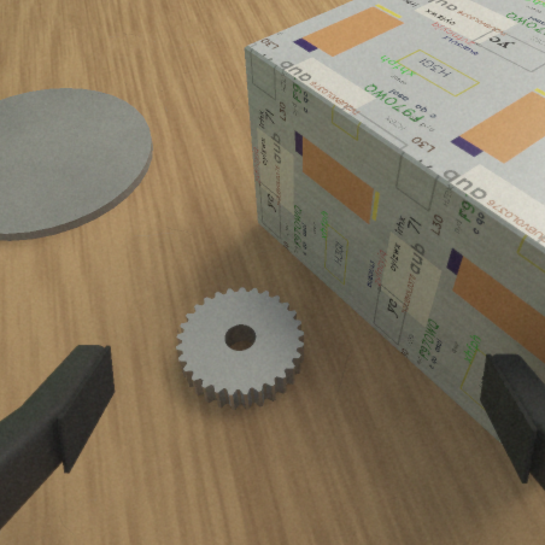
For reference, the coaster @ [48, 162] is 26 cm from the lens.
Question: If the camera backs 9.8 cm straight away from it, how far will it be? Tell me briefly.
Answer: That would be 35.8 cm.

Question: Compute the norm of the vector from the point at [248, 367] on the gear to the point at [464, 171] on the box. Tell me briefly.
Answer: Straight line: 8.7 cm.

